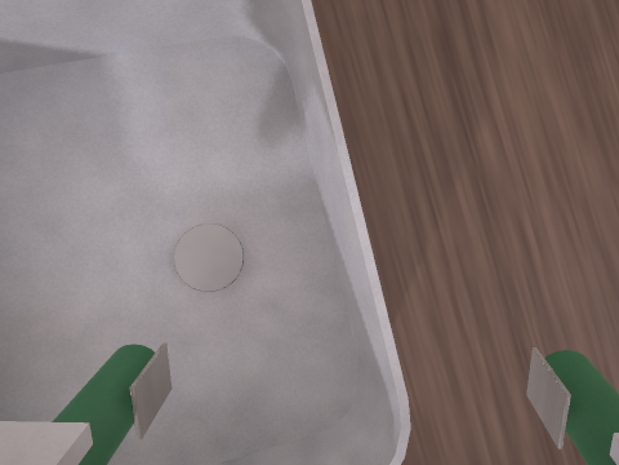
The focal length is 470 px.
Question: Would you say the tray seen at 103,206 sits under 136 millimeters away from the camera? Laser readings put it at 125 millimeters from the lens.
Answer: Yes

